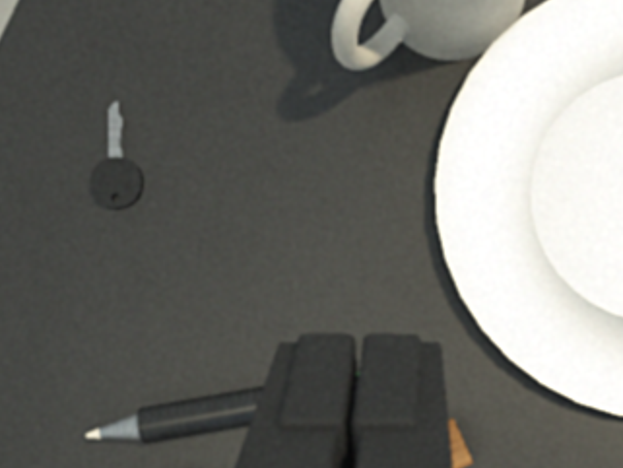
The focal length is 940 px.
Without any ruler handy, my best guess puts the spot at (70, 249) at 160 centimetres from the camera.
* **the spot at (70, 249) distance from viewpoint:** 45.8 centimetres
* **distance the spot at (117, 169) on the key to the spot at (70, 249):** 4.3 centimetres
